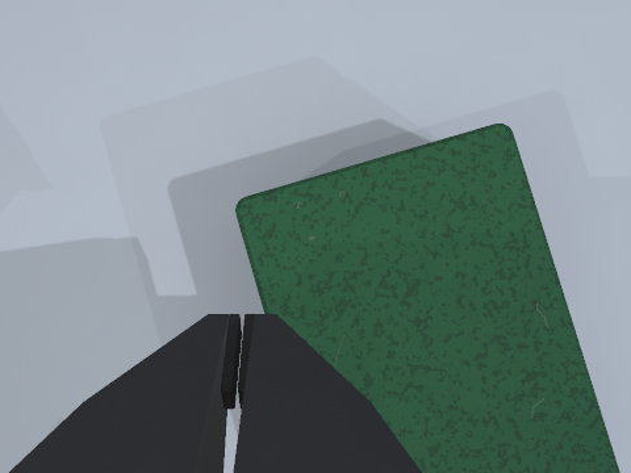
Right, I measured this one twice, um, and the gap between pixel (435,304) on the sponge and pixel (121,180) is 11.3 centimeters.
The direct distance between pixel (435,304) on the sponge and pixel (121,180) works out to 11.3 centimeters.
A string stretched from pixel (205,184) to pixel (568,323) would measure 11.9 centimeters.
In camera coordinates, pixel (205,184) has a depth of 19 centimeters.
